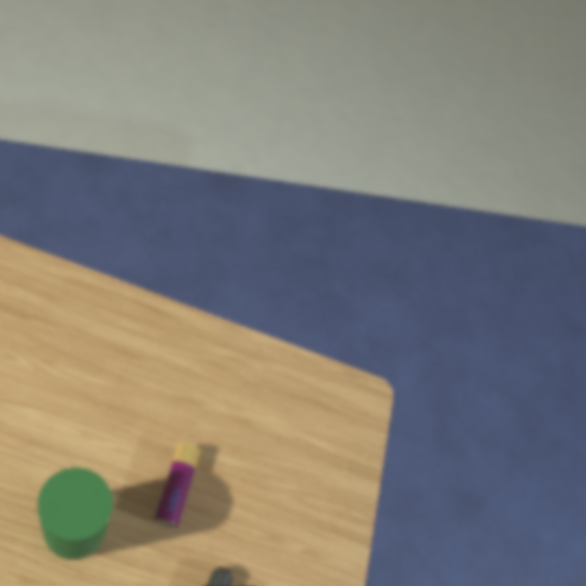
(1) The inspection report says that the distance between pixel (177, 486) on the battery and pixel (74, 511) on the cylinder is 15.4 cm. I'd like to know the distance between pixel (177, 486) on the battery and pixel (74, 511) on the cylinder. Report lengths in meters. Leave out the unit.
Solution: 0.154
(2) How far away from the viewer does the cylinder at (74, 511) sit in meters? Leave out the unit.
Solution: 0.464
